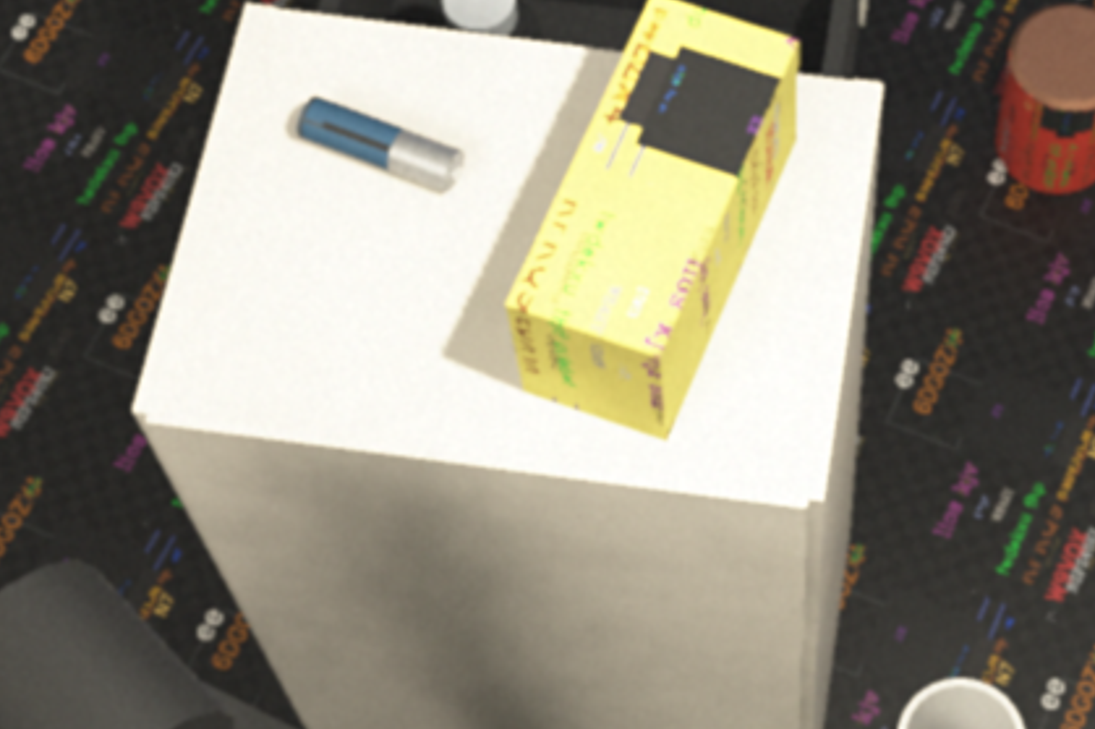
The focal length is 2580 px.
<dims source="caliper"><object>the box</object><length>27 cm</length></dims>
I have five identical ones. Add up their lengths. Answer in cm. 135
